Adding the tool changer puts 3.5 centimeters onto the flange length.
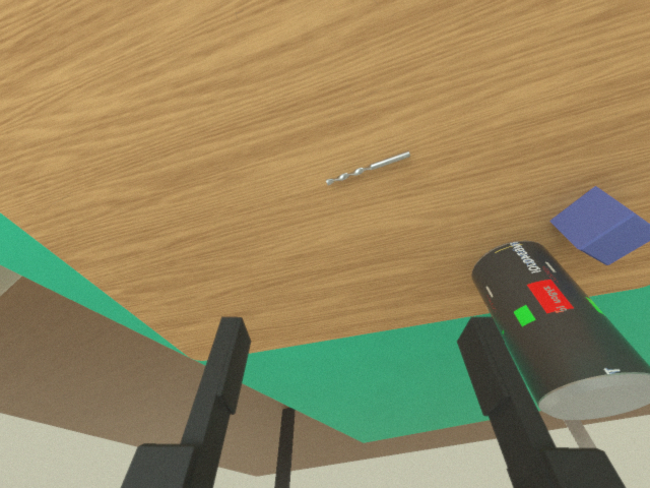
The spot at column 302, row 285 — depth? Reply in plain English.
The spot at column 302, row 285 sits about 28.6 centimeters away.

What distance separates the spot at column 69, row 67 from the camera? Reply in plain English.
16.1 centimeters or so.

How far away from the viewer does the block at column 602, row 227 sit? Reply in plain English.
Approximately 19.7 centimeters.

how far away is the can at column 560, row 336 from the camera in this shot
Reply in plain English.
18.2 centimeters, roughly.

